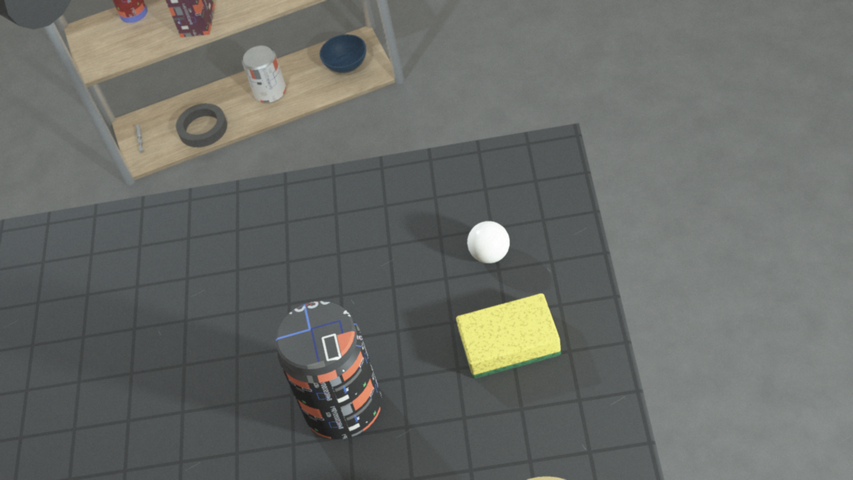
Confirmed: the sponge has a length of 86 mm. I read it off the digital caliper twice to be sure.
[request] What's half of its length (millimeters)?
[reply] It works out to 43 mm.
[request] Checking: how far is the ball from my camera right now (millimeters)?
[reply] 1179 mm from the camera.
